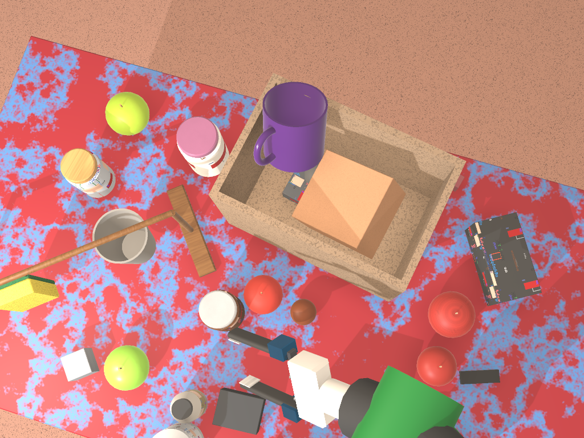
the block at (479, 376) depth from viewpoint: 108.8 cm
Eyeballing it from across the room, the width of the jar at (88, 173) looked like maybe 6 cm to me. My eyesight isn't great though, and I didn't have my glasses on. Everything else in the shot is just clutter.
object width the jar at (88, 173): 5.8 cm
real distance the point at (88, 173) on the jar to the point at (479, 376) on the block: 70.1 cm
